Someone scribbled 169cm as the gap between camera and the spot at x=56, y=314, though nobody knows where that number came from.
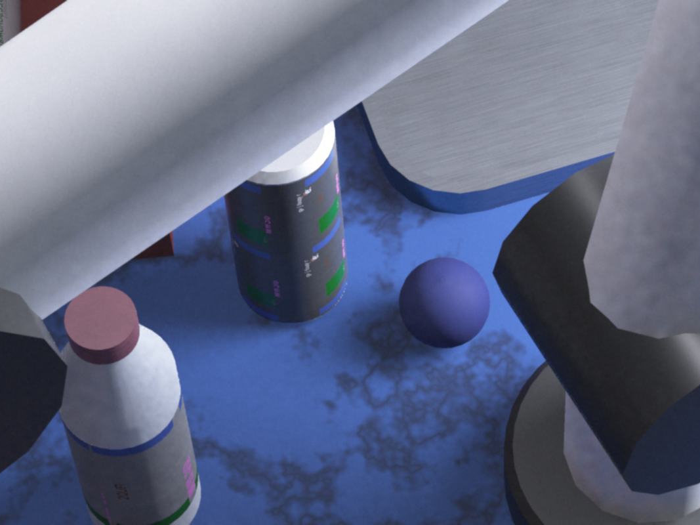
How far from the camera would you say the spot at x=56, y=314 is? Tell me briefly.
Estimated at 141.2cm.

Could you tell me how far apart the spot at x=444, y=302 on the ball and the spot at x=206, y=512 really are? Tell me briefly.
Around 14.6cm, point to point.

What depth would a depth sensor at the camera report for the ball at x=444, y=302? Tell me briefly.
It's roughly 136cm from the lens.

